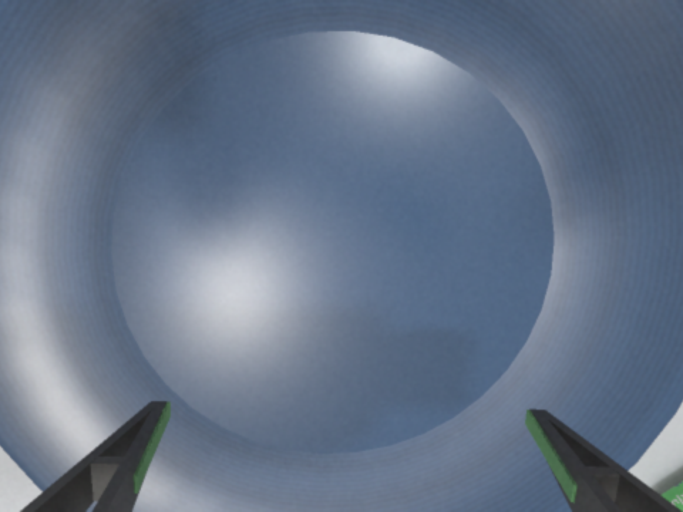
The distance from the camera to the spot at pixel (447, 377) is 0.239 meters.
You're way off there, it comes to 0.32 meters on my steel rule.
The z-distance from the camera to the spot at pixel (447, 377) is 0.32 meters.
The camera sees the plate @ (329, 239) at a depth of 0.294 meters.
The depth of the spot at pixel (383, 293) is 0.304 meters.
